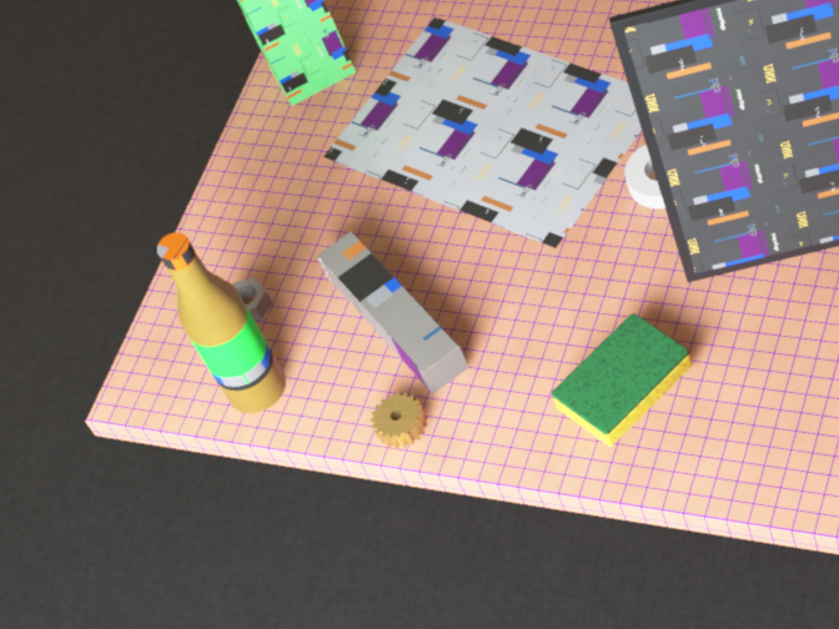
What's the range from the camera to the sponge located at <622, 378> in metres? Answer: 2.04 m
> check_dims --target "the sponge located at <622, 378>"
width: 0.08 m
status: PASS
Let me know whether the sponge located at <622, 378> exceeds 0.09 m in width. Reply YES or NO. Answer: NO
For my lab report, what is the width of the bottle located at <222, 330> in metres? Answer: 0.06 m
